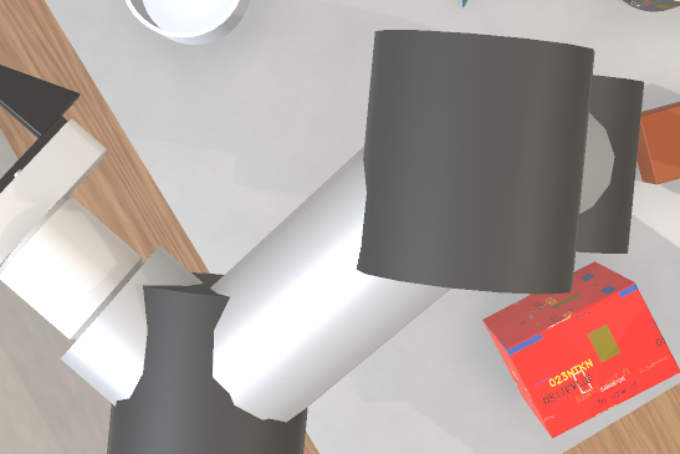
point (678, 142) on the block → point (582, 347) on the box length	18.8 cm
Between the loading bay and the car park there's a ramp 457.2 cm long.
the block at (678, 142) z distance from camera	112.5 cm
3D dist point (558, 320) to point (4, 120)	121.9 cm
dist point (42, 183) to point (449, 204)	23.6 cm
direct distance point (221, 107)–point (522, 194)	53.1 cm
